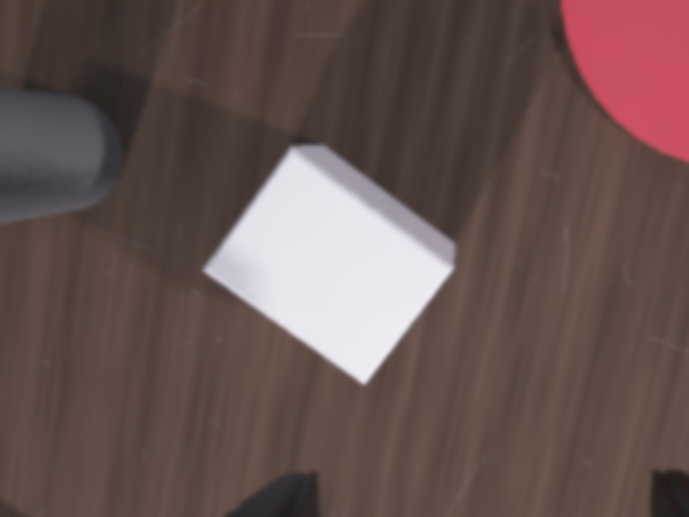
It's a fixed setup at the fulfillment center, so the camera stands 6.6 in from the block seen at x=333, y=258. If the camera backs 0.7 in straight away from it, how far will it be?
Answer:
7.3 in
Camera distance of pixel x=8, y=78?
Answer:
8.4 in
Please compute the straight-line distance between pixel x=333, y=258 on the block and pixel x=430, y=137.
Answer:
2 in
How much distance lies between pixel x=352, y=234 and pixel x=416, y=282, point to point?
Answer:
0.7 in
